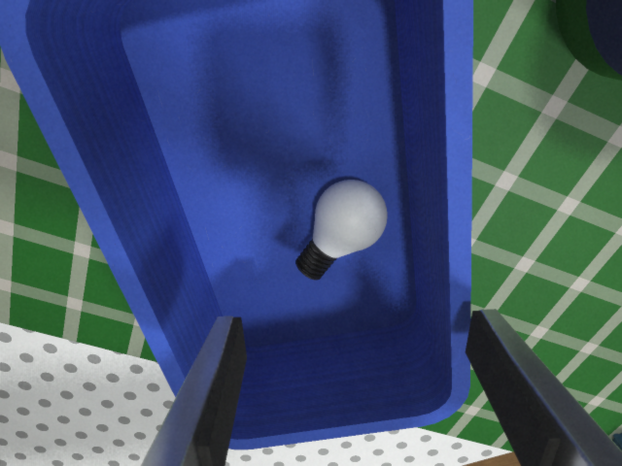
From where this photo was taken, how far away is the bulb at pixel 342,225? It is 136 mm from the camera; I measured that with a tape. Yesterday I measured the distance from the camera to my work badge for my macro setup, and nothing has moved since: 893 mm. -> 136 mm
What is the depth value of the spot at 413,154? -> roughly 138 mm
